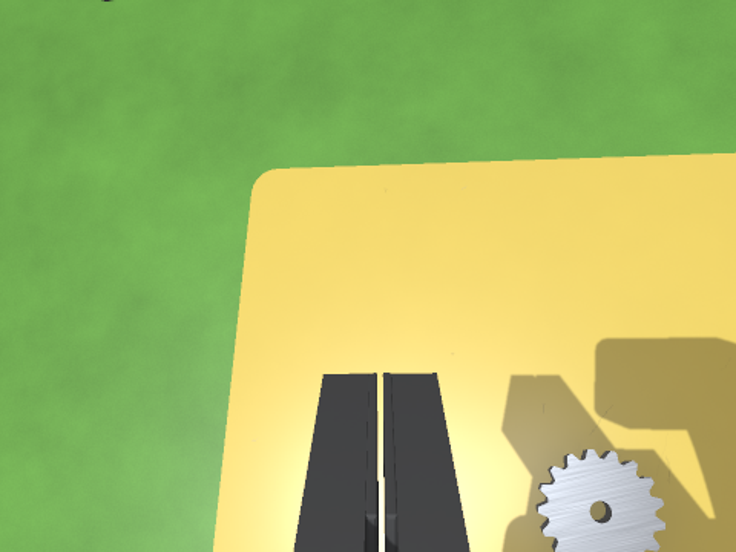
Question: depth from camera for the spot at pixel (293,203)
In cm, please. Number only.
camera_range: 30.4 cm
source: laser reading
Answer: 30.4

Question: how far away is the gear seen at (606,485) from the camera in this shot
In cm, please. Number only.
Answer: 23.2

